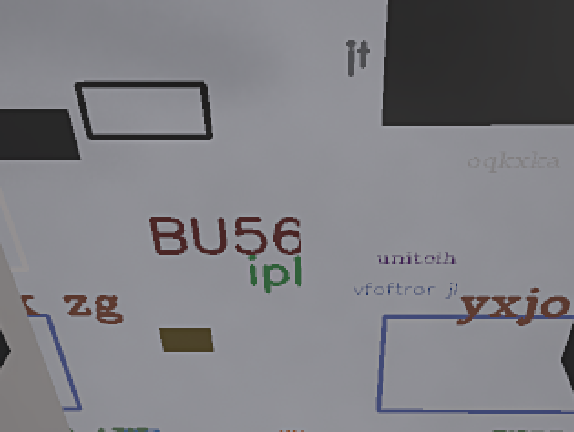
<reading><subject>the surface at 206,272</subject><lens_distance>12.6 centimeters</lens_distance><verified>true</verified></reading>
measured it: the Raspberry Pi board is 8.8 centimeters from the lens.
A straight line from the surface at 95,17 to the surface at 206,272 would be 5.7 centimeters long.
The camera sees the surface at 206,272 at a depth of 12.6 centimeters.
